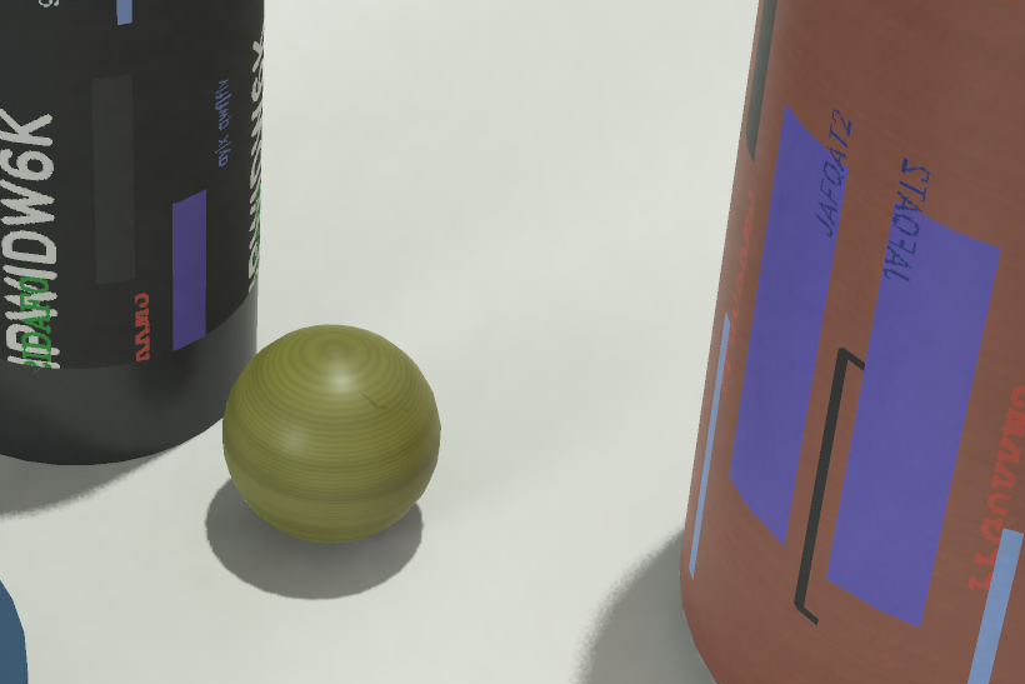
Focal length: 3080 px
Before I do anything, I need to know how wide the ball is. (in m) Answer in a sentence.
The ball has a width of 0.024 m.

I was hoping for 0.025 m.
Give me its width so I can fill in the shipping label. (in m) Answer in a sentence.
The ball measures 0.024 m across.

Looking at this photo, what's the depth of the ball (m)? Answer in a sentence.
The camera sees the ball at a depth of 0.34 m.

